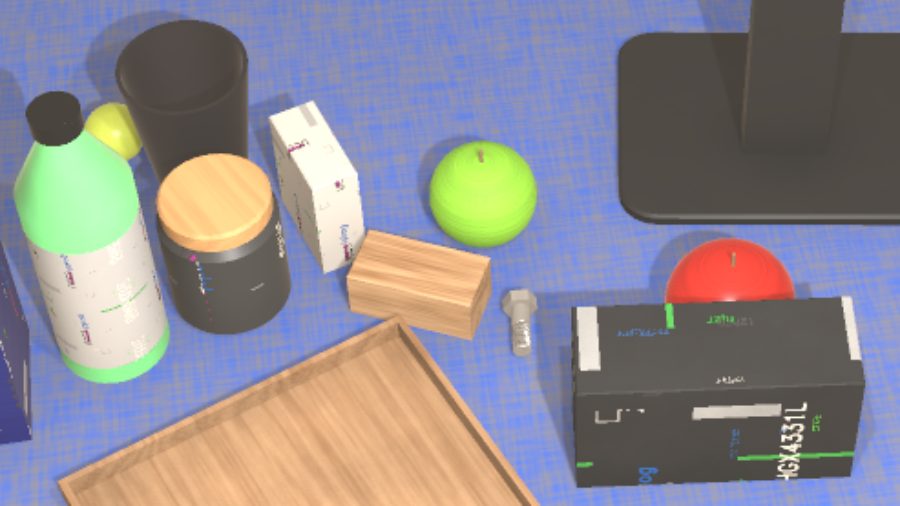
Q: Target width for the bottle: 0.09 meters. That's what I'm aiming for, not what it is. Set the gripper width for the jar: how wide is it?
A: about 0.07 meters
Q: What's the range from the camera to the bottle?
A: about 1.26 meters
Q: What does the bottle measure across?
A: about 0.07 meters
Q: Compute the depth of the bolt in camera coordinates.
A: about 1.37 meters
